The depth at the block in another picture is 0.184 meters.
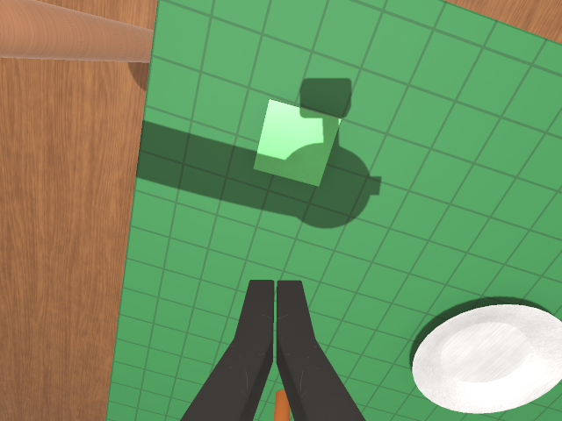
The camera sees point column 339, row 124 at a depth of 0.327 meters.
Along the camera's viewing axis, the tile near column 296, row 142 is 0.338 meters out.
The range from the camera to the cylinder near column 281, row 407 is 0.482 meters.
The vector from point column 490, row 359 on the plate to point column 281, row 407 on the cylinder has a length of 0.309 meters.
